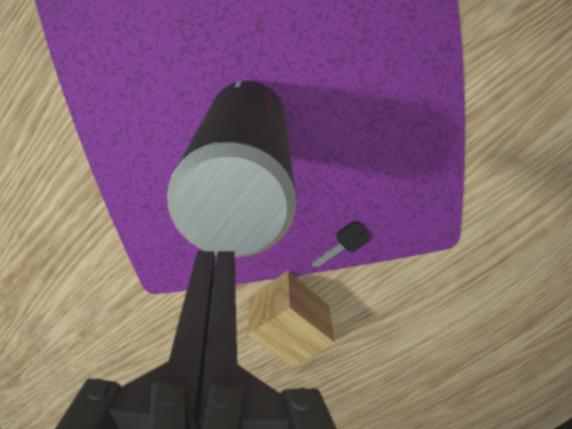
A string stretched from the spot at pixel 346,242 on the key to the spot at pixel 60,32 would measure 27.7 centimeters.
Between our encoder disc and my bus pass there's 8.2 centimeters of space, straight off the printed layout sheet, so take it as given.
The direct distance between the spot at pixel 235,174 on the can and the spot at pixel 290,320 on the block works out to 18.9 centimeters.
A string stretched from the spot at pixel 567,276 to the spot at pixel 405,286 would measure 20.8 centimeters.
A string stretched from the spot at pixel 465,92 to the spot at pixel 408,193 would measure 9.2 centimeters.
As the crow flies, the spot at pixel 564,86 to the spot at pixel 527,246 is 15.8 centimeters.
